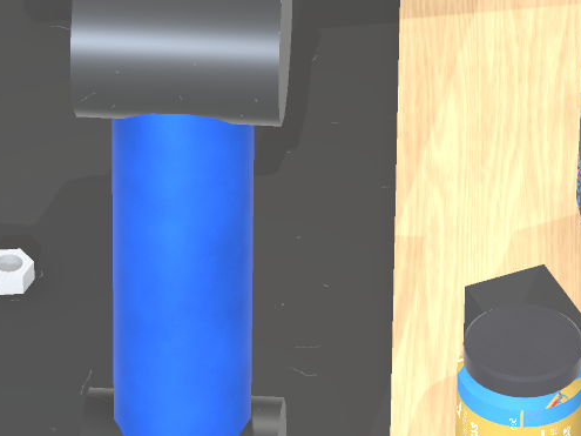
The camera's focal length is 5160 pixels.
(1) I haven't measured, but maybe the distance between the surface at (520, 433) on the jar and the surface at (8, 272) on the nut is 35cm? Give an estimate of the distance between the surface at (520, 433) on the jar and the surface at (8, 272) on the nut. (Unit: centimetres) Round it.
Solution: 39
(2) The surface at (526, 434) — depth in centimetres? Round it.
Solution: 279
